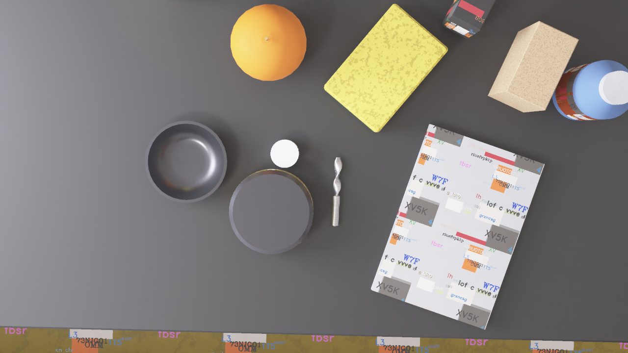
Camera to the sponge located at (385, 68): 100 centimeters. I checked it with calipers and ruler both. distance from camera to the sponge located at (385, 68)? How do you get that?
Distance ≈ 100.0 cm, as given
No estimate is needed, so the answer is 100.0 cm.
